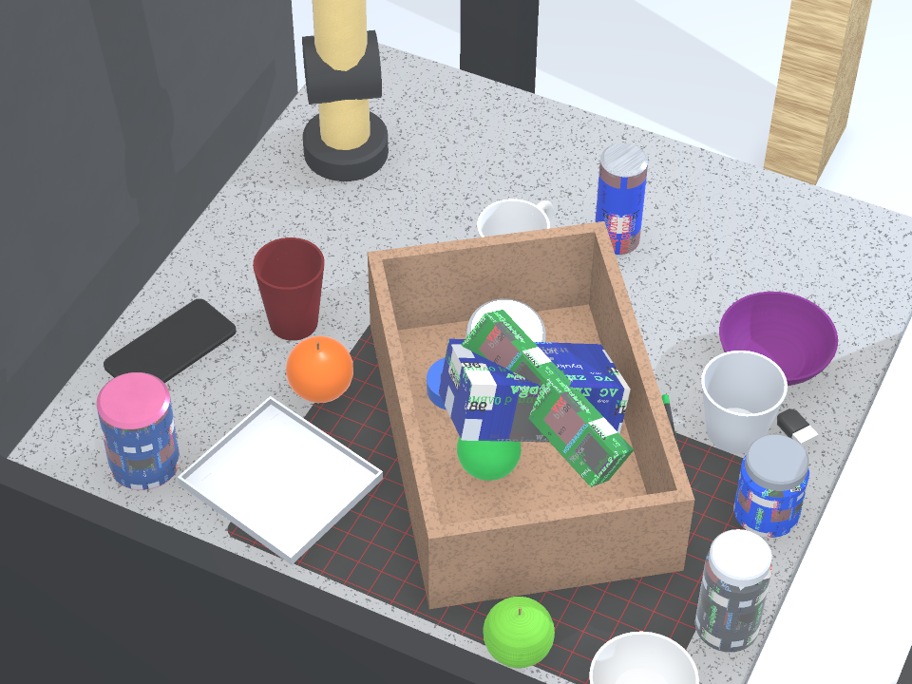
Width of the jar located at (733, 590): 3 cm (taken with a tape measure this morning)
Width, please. 3 cm wide.
